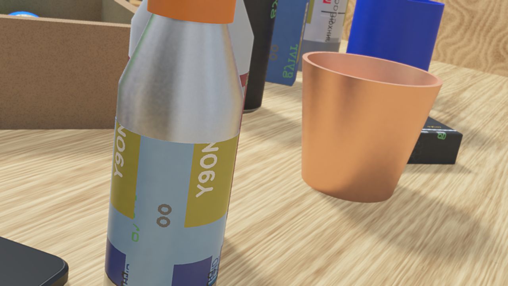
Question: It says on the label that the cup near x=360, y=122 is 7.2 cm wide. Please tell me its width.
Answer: 7.2 cm

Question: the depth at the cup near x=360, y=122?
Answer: about 33.7 cm

